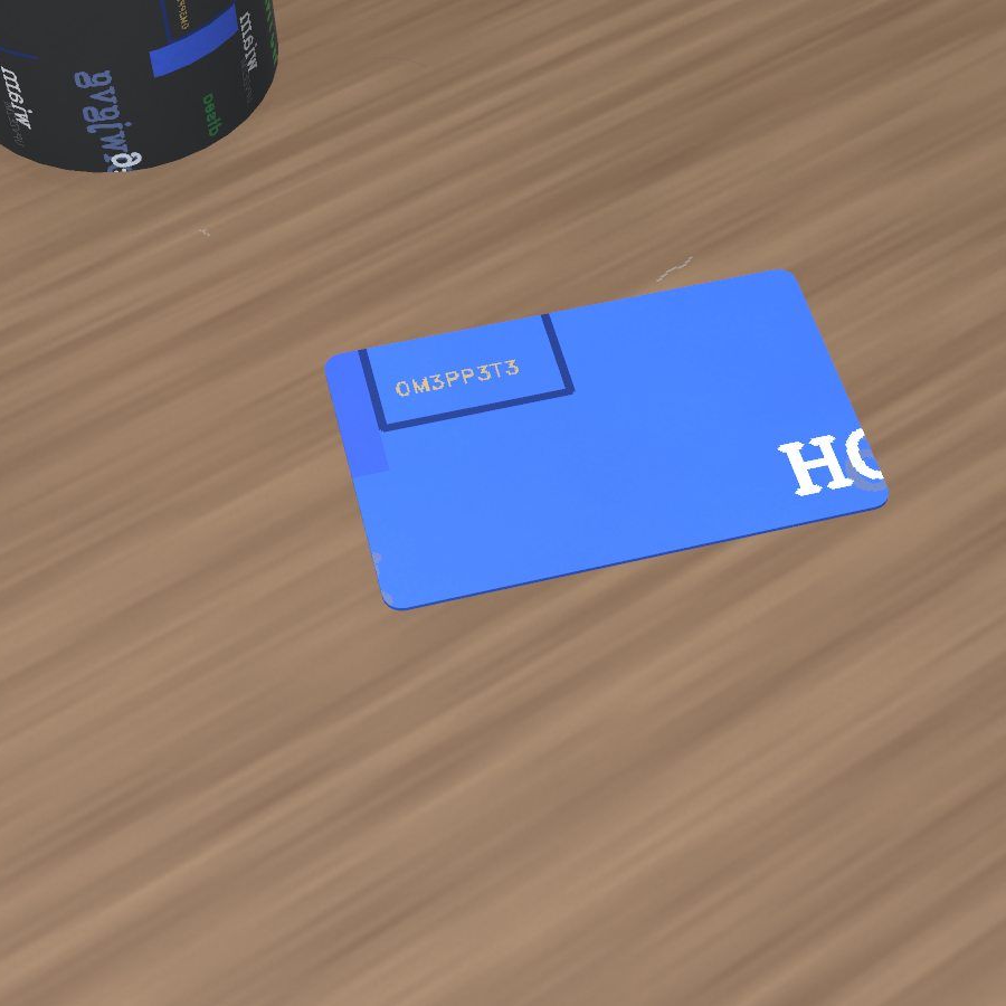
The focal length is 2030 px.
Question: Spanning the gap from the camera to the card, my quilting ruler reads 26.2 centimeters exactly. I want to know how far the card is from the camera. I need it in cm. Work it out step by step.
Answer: Depth = 26.2 cm (your figure)
Answer: 26.2 cm
